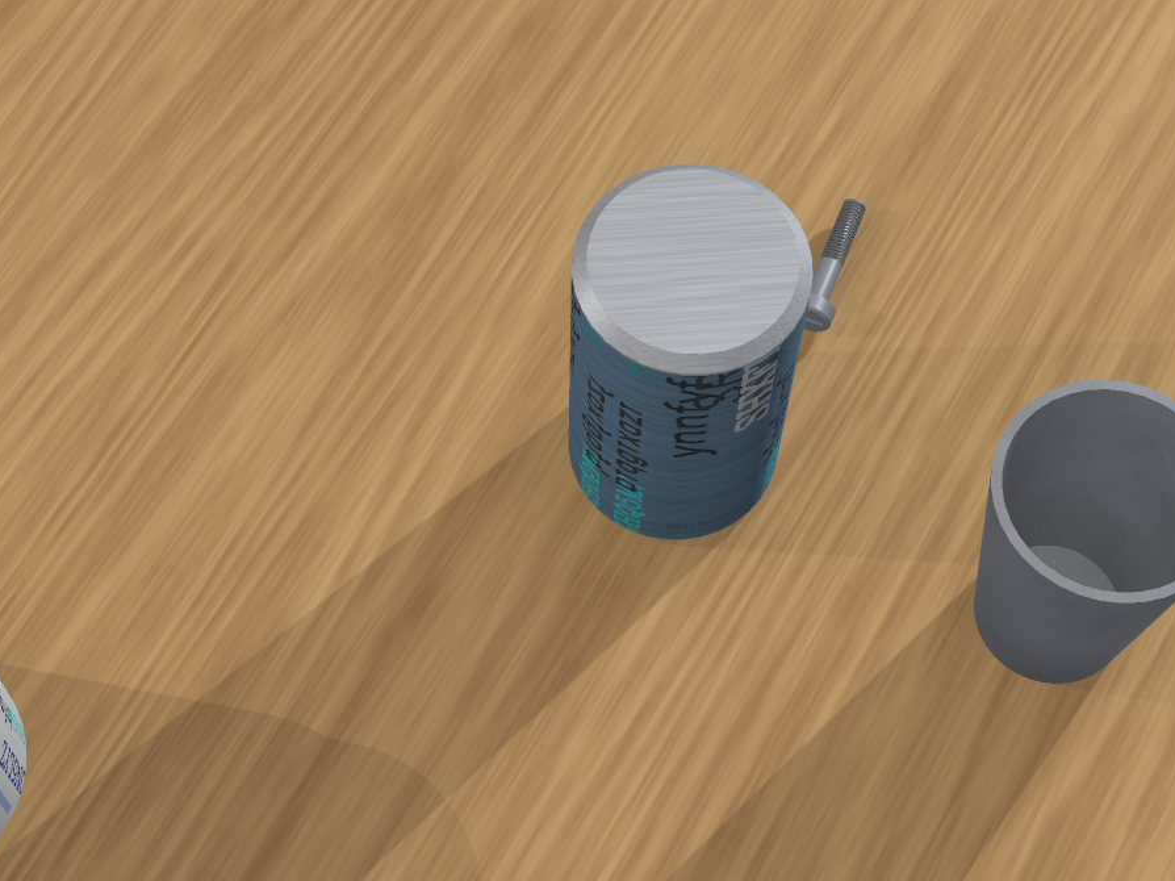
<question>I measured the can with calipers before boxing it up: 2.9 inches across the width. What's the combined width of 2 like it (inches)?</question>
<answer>5.8 inches</answer>
